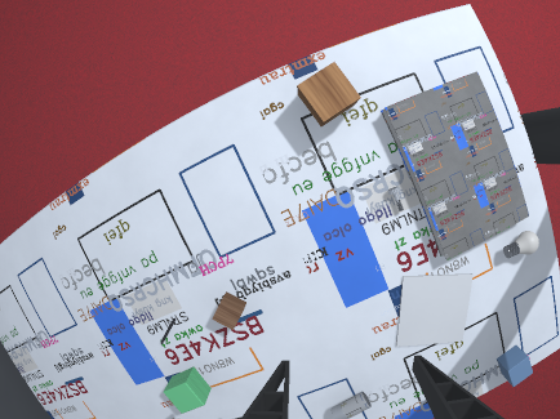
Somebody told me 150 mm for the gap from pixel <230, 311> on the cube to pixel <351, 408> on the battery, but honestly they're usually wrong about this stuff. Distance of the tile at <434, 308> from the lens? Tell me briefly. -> 393 mm or so.
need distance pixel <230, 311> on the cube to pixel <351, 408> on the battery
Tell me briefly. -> About 210 mm apart.
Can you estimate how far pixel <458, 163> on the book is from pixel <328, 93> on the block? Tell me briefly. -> About 167 mm apart.
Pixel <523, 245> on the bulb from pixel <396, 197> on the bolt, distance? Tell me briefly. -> Somewhere around 180 mm.
